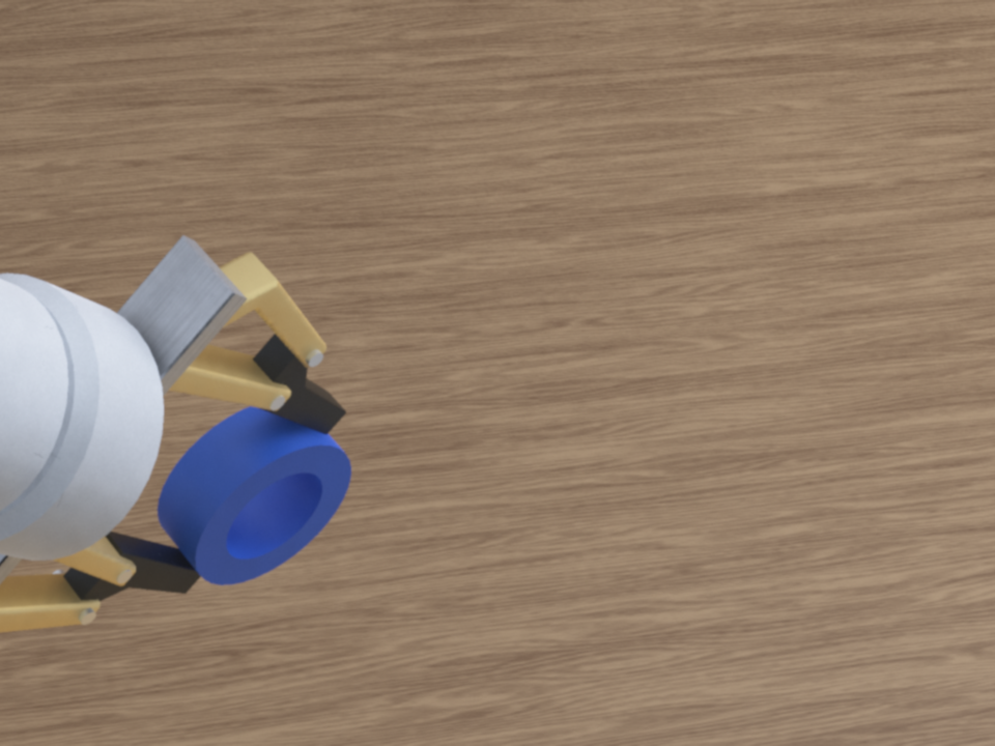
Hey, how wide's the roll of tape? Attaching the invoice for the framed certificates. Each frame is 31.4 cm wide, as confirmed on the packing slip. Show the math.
Distance from the camera ≈ 50.9 cm
Edges: (181, 551), (321, 434)
Span in pixels = √((321 − 181)² + (551 − 434)²) = 182 px
Focal length ≈ 1890 px
Actual span = distance from the camera × span in pixels / focal length = 50.9 × 182 / 1890 = 4.9 cm
